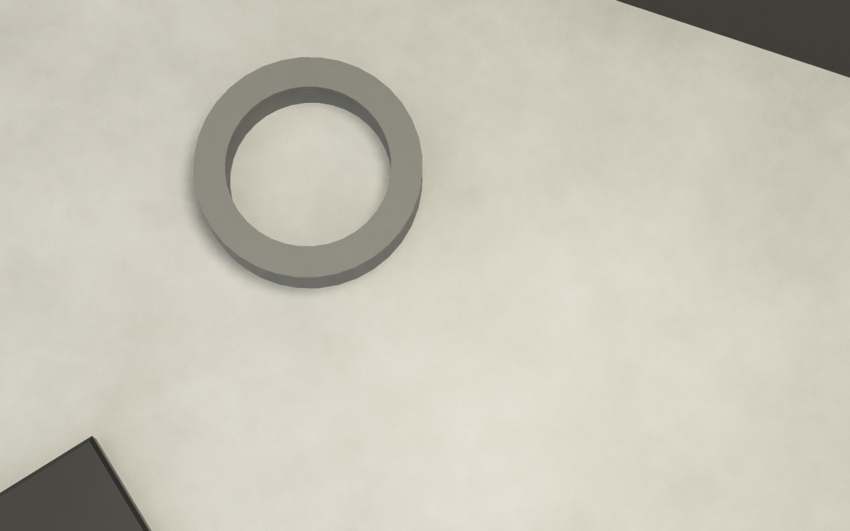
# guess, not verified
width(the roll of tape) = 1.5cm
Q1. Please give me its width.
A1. 10.4cm.

